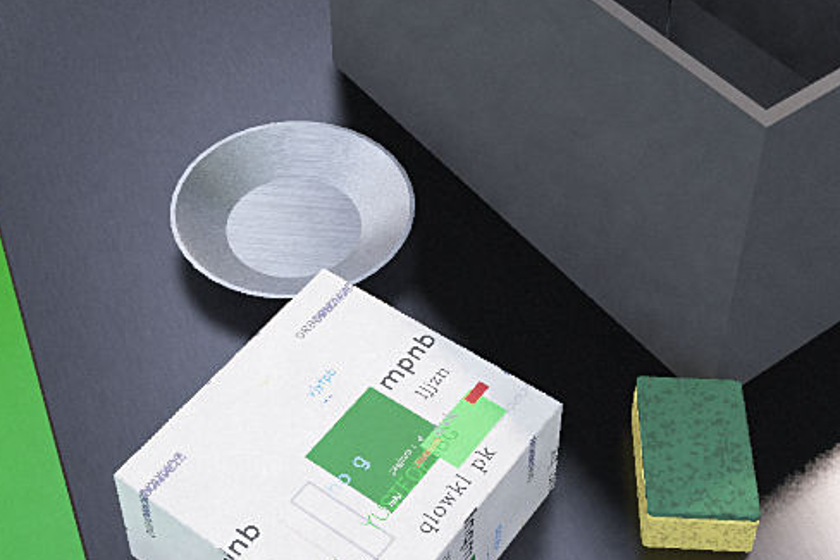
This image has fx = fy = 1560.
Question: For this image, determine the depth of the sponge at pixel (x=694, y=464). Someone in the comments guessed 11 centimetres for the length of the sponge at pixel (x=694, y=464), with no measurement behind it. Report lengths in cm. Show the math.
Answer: Actual span ≈ 9.2 cm
Endpoints: (688, 379), (702, 549)
Apparent span = sqrt((702 - 688)^2 + (549 - 379)^2) = 171 px
Distance from the camera = focal length * actual span / apparent span = 1560 * 9.2 / 171 = 83.9 cm
